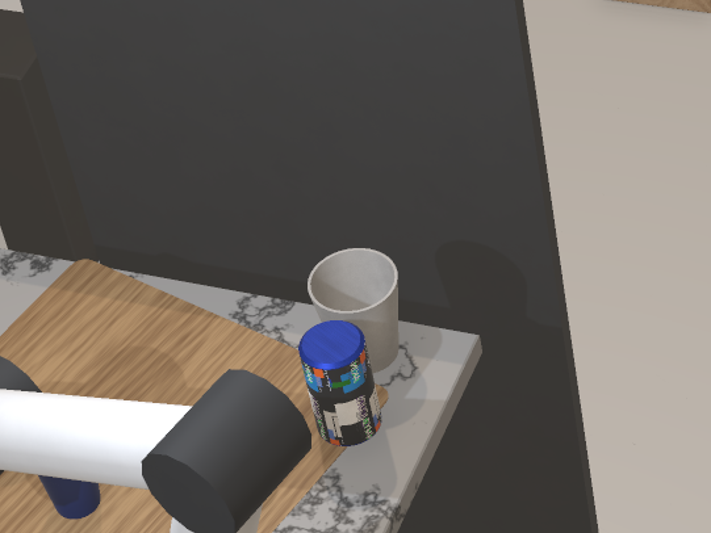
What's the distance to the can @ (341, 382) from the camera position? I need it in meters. 2.74 m
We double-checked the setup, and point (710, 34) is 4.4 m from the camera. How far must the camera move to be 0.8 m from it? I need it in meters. 3.6 m
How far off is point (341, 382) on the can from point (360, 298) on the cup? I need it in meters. 0.17 m
